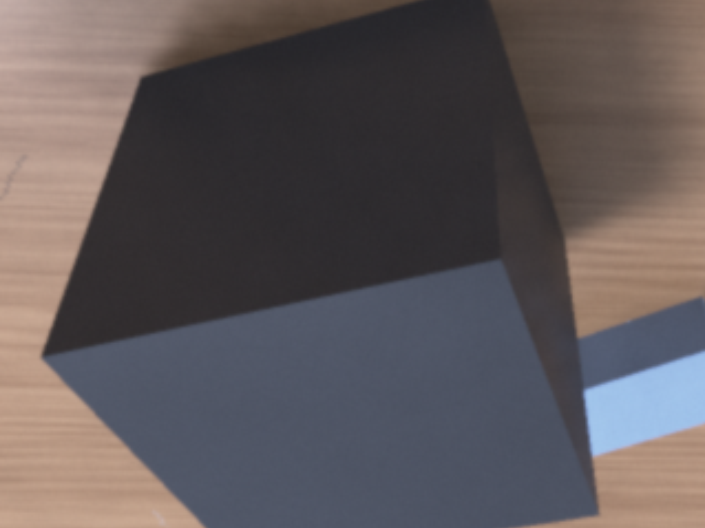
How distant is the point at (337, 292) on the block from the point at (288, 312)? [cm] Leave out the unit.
0.5
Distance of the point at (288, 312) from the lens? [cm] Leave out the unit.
8.2
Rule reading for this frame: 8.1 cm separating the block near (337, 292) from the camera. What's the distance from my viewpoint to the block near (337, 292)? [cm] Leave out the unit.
8.1
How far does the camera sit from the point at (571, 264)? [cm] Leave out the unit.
13.6
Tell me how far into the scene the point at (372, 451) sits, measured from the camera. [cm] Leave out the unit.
9.7
